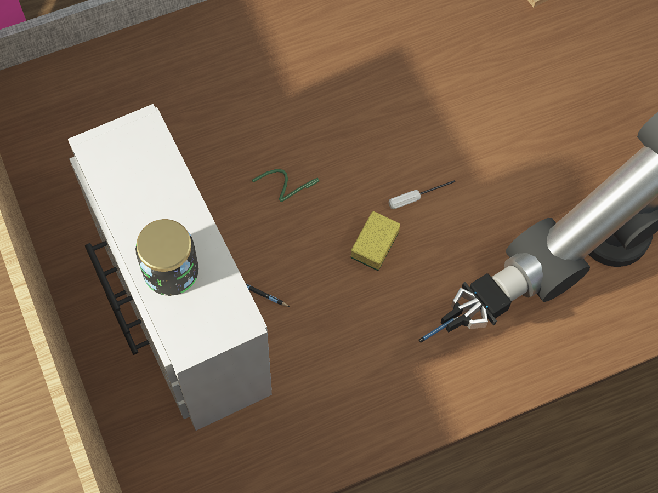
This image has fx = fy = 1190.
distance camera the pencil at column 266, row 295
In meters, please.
2.28 m
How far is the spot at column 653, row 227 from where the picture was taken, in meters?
2.21 m
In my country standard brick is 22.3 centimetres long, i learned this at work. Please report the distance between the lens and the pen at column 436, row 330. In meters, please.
2.15 m
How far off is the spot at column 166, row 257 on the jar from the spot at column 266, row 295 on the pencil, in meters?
0.51 m
